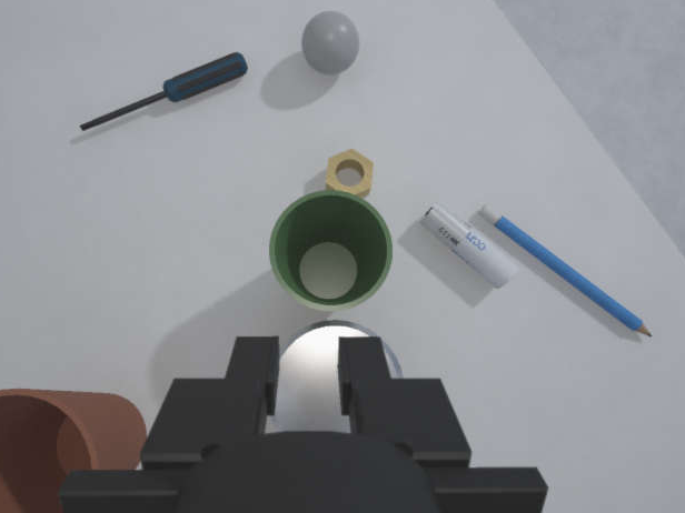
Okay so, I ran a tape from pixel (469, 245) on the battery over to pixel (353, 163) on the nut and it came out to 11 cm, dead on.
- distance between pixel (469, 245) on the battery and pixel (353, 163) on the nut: 11 cm
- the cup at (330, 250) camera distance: 34.8 cm
